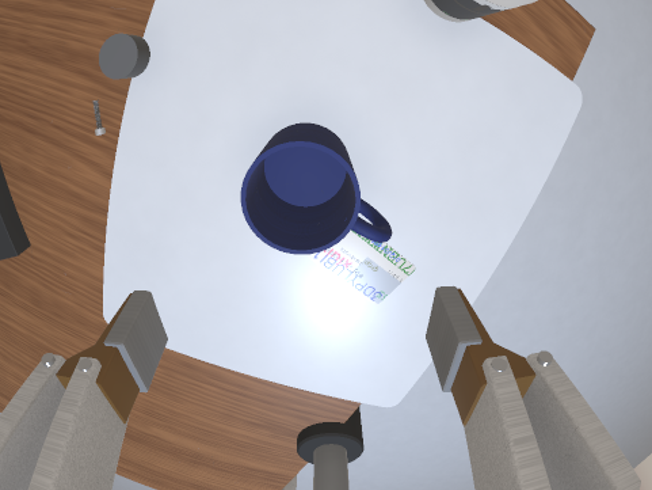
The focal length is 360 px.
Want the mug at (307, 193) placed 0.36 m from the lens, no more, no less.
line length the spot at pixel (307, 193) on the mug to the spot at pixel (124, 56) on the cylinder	0.18 m
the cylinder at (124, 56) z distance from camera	0.21 m
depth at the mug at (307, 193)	0.28 m
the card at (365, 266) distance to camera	0.32 m
